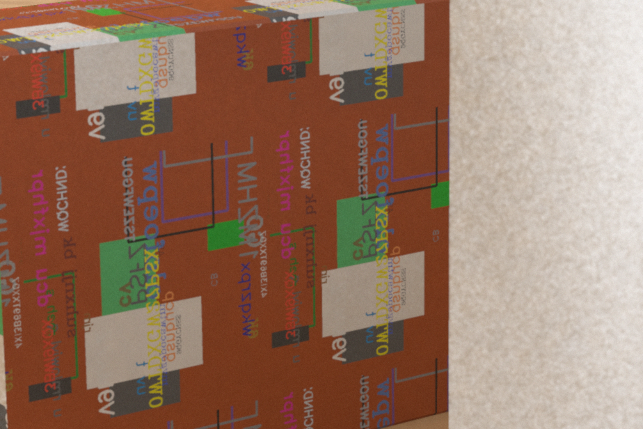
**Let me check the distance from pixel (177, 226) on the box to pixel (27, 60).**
I get 1.8 inches.

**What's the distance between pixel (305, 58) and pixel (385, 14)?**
Estimated: 0.8 inches.

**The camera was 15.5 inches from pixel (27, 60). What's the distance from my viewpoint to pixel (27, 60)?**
That's given as 15.5 inches.

